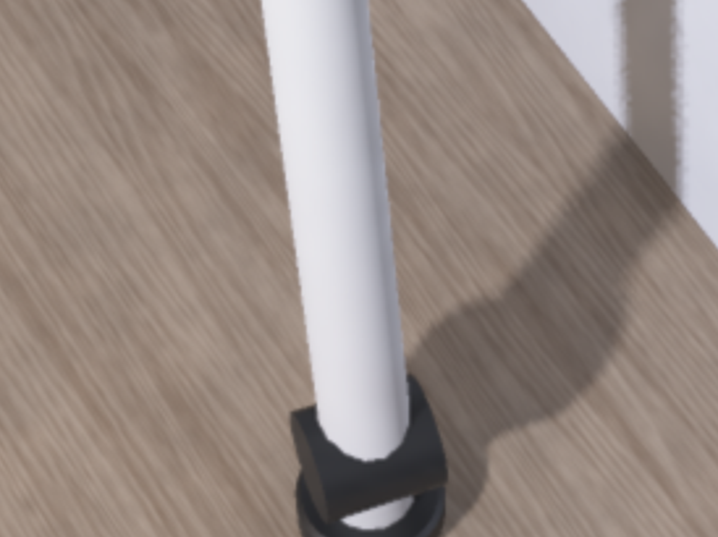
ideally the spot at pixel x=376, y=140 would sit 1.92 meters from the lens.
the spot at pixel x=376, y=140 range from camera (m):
1.96
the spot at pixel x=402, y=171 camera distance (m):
2.44
